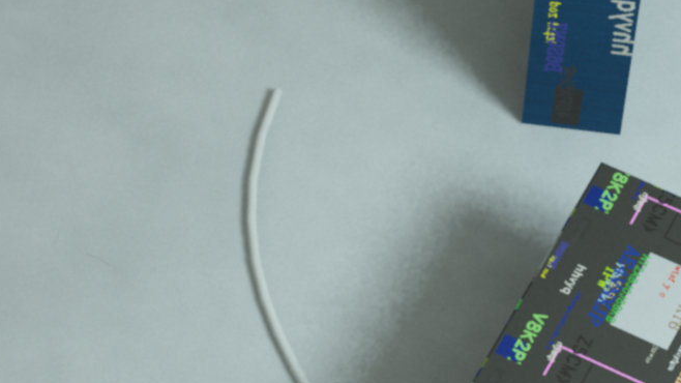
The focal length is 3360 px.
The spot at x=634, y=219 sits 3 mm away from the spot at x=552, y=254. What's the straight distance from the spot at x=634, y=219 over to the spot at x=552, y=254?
3 mm can't be right. It looks like about 3 centimeters.
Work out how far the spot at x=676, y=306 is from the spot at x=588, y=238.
Approximately 3.7 centimeters.
